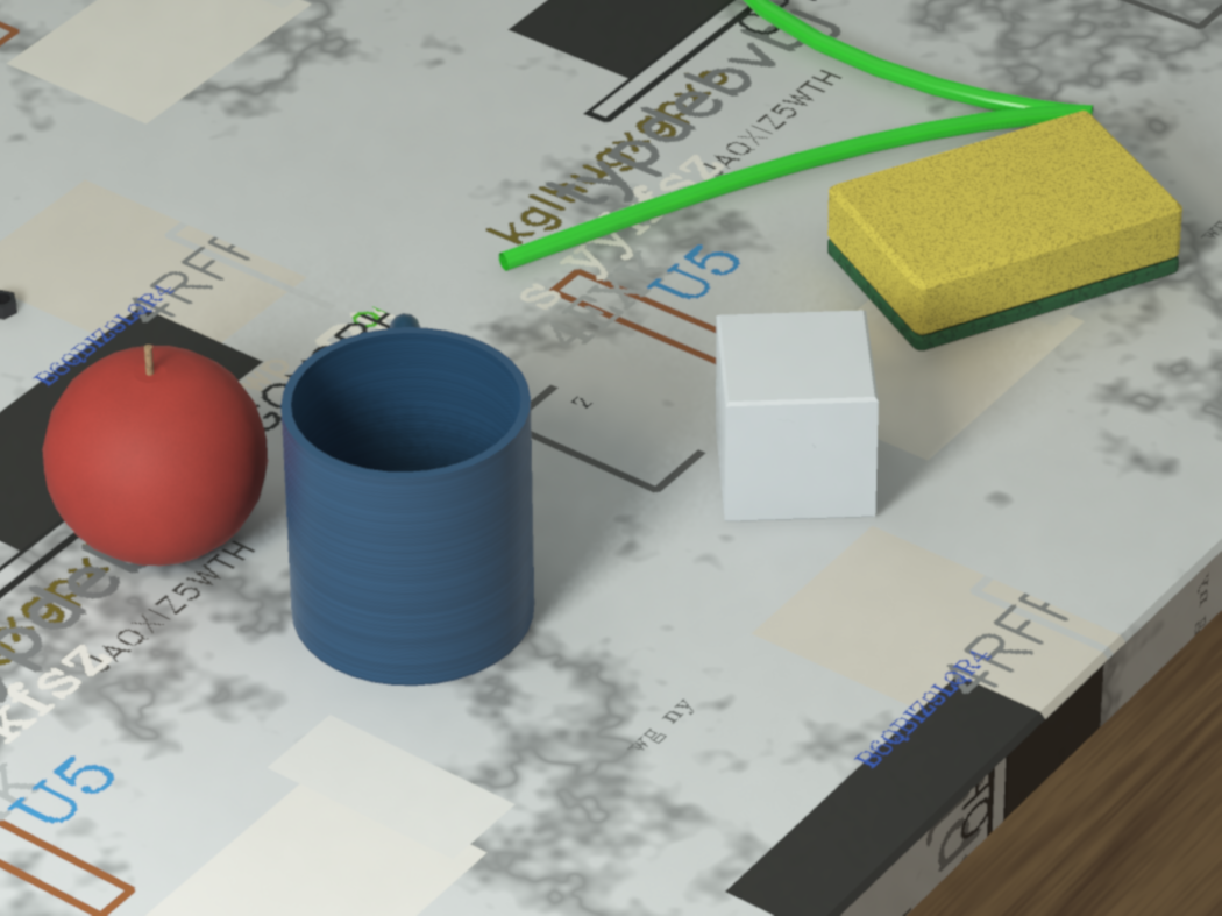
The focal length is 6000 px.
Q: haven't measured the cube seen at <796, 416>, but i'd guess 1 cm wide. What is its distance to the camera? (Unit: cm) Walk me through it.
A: Real size ≈ 5.1 cm
Endpoints: (715, 418), (878, 413)
Apparent size = √((878 − 715)² + (418 − 413)²) = 163 px
Distance from the camera = focal length × real size / apparent size = 6000 × 5.1 / 163 = 187.7 cm
